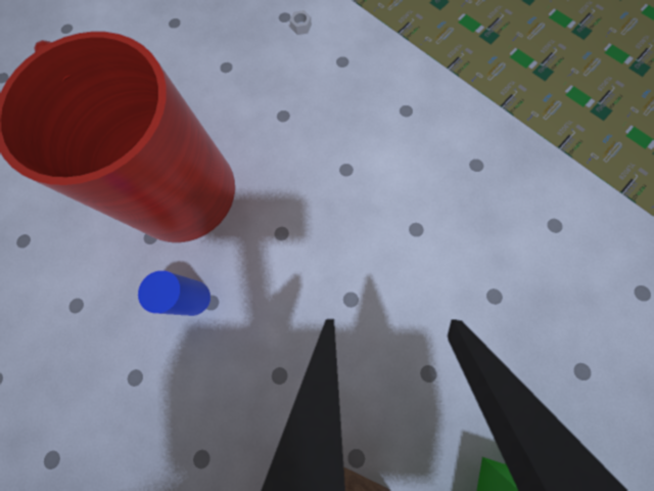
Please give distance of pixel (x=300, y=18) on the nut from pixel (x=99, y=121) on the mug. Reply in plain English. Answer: The distance is about 5.9 in.
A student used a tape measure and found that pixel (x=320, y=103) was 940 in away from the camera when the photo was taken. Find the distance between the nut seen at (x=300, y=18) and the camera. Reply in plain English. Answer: 9.2 in or so.
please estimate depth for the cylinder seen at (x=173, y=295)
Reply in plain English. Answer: Roughly 6.1 in from the viewpoint.
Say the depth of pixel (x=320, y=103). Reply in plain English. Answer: Roughly 8.6 in. The 940 in figure must have the wrong number or unit.
